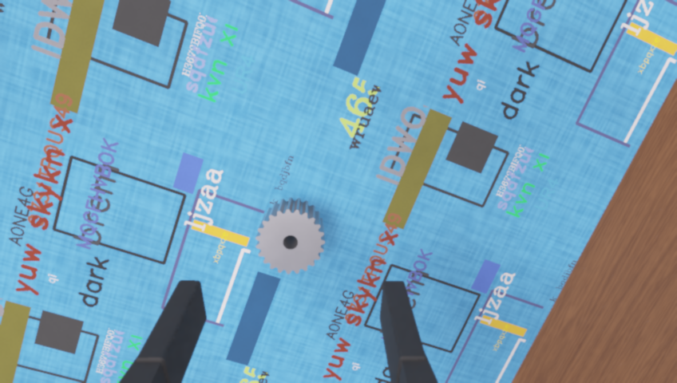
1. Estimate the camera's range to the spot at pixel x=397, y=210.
Looks like 19.2 cm.
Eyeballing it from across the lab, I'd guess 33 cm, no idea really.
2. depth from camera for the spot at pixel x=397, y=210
Maybe 19.2 cm.
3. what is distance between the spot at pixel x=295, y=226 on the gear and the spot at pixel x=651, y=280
I'd say 127.4 cm.
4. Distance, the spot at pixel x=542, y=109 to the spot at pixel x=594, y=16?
Roughly 4.9 cm in a straight line.
